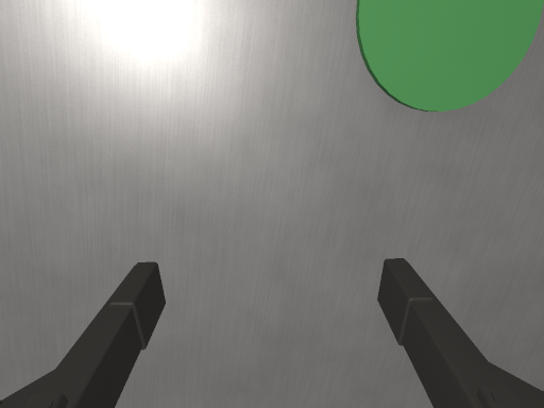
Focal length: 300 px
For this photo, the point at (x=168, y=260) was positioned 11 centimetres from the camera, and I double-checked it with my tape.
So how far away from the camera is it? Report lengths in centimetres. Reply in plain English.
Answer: The depth is 11 centimetres.
